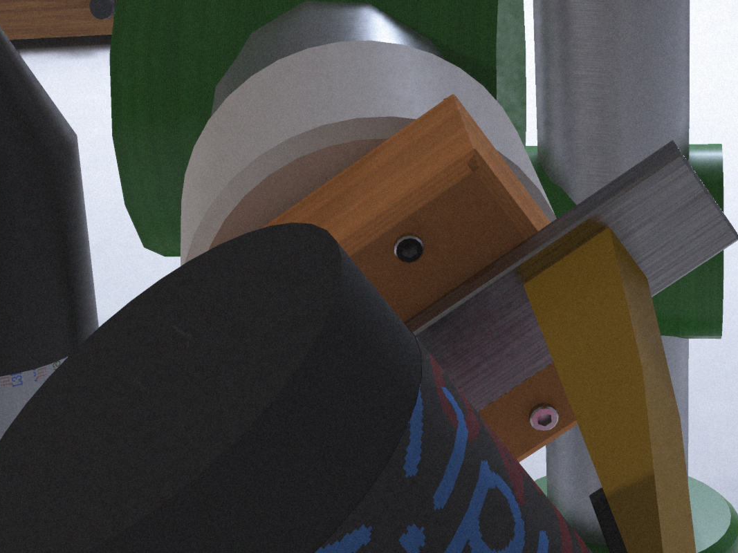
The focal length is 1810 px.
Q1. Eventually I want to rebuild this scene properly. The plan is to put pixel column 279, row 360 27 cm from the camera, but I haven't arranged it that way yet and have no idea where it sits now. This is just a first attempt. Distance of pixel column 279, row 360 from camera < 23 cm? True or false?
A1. true

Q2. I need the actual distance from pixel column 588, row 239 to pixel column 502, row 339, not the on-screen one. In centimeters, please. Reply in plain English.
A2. ~2 cm

